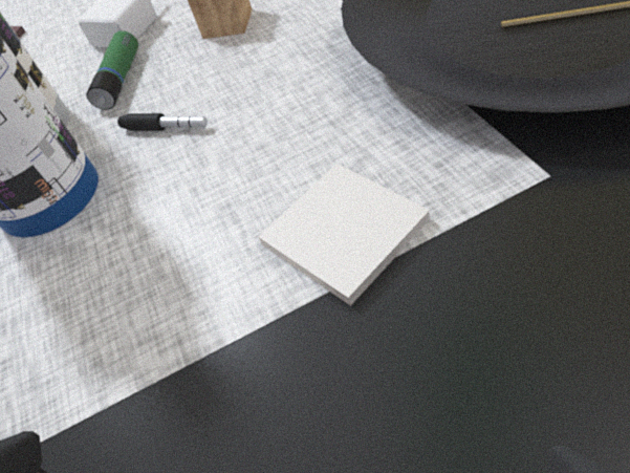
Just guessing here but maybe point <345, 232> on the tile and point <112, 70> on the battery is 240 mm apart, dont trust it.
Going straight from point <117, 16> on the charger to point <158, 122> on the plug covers 117 mm.
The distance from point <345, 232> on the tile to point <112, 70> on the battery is 212 mm.
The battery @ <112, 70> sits 354 mm from the camera.
